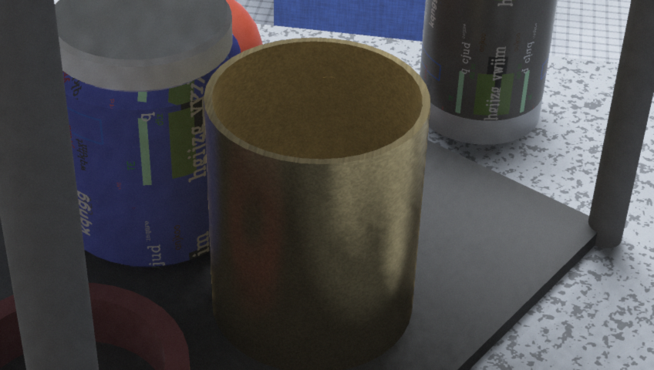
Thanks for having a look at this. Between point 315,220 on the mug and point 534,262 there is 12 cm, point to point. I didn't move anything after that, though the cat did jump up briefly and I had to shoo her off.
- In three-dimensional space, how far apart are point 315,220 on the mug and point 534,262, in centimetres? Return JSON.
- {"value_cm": 12}
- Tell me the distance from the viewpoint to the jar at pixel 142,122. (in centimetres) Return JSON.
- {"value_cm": 41.9}
